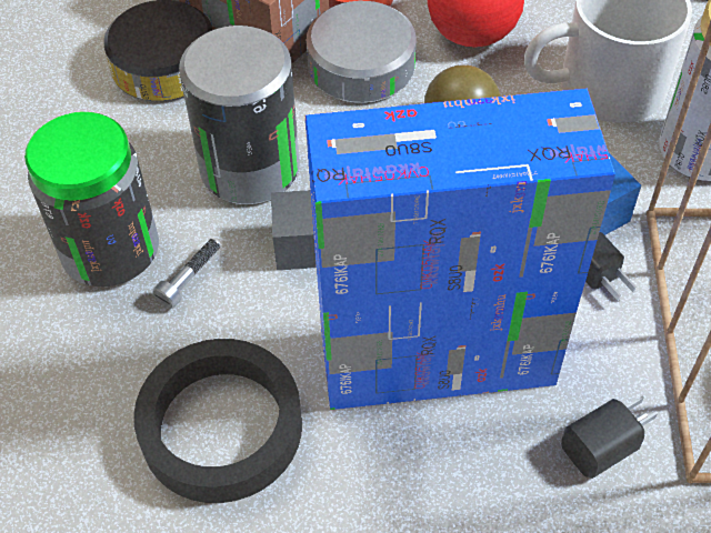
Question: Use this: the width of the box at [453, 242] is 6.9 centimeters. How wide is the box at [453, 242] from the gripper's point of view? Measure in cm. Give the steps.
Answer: Actual size = 6.9 cm (as stated)
Answer: 6.9 cm
